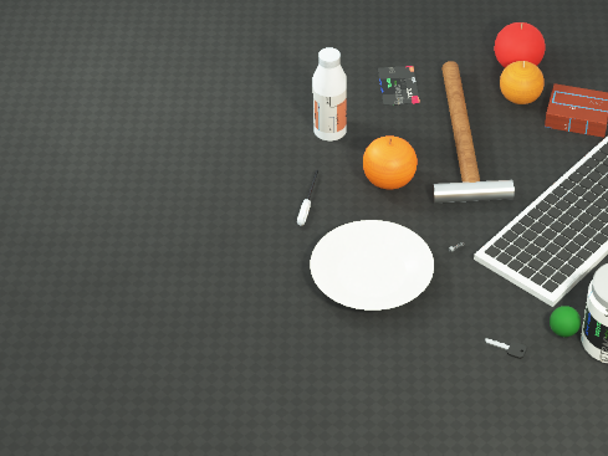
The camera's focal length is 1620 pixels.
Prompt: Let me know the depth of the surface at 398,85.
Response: 2.41 metres

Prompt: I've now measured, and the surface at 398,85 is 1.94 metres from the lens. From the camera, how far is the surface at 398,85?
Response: 1.94 metres

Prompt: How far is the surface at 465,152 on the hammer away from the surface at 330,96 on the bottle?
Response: 0.17 metres

